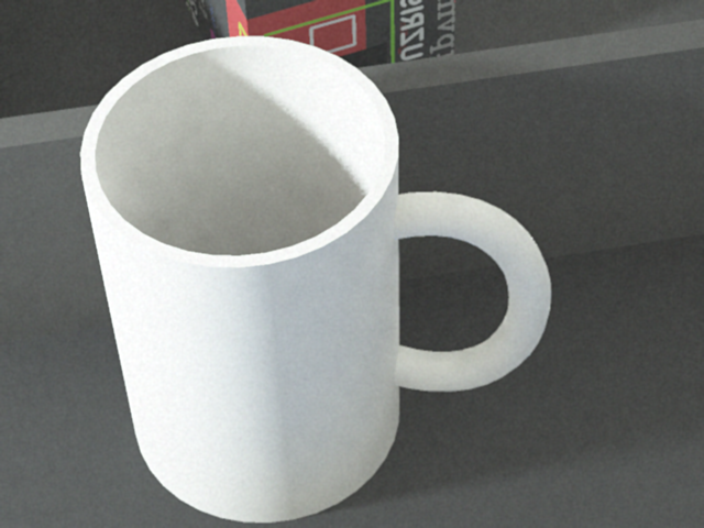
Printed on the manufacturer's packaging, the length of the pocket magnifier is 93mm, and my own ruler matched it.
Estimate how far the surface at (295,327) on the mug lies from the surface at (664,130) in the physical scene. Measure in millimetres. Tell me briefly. Roughly 135mm.
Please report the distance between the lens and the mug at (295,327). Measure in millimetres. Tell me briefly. About 388mm from the camera.
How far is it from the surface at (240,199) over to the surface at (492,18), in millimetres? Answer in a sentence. They're about 145mm apart.
